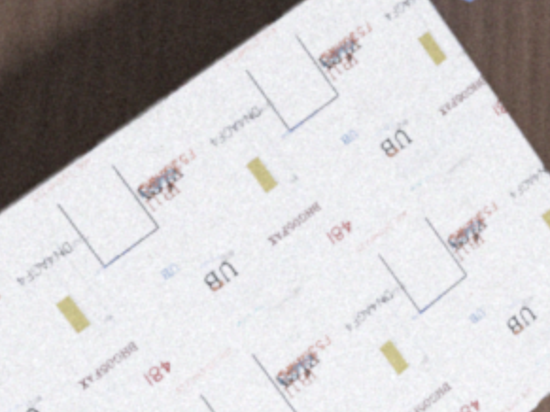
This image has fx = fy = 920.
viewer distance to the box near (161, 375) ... 21.9 centimeters
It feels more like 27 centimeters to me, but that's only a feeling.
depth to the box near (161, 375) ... 21.9 centimeters
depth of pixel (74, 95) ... 25.5 centimeters
